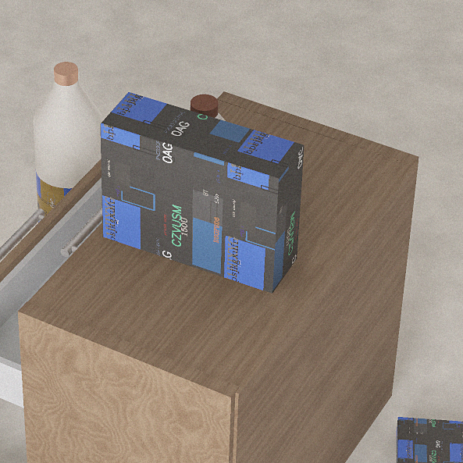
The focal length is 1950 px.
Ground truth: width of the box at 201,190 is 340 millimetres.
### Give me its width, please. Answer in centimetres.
34 cm

